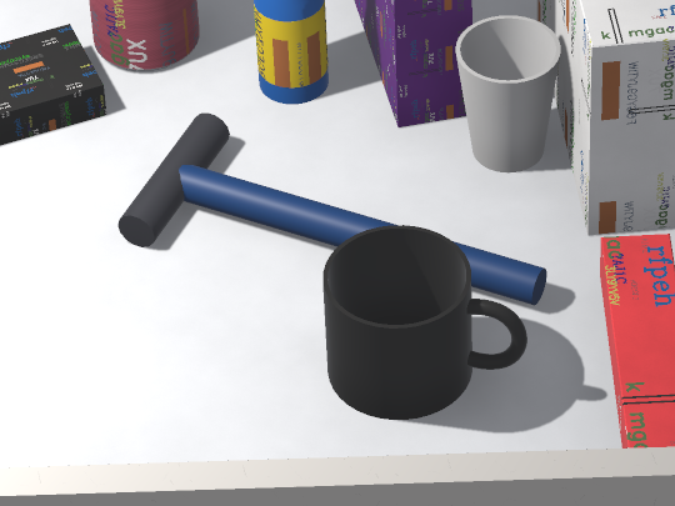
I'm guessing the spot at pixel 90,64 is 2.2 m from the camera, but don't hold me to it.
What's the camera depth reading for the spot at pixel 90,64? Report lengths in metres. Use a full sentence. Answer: The distance from the camera to the spot at pixel 90,64 is 2.33 m.
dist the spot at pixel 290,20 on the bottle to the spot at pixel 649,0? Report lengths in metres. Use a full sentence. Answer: In the real scene, the spot at pixel 290,20 on the bottle and the spot at pixel 649,0 are separated by 0.27 m, point to point.
